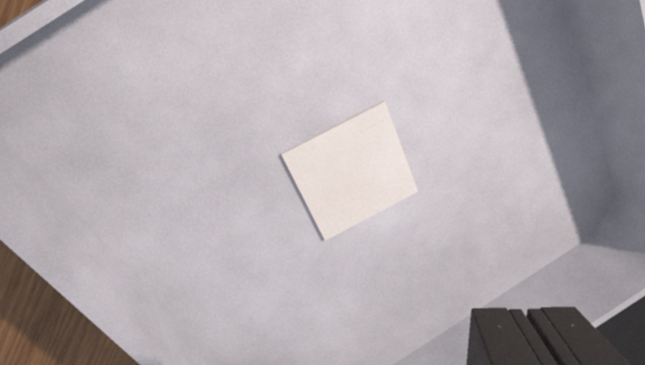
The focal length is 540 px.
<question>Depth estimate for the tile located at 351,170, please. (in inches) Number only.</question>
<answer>9.5</answer>
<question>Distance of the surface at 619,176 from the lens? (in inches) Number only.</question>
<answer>11.2</answer>
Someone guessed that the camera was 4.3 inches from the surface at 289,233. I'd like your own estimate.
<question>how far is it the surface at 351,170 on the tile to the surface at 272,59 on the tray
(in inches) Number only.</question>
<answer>2.4</answer>
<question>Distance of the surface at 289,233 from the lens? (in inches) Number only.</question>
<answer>9.8</answer>
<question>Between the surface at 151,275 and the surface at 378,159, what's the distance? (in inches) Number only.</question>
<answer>4.4</answer>
